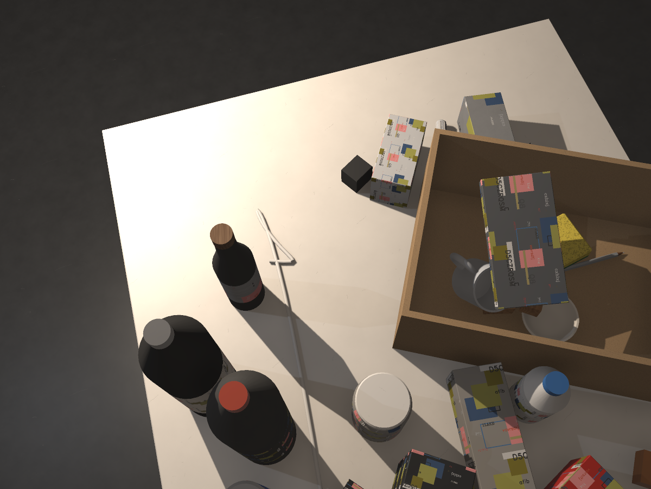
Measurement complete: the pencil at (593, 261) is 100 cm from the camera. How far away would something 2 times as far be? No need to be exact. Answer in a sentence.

That would be 200 cm.

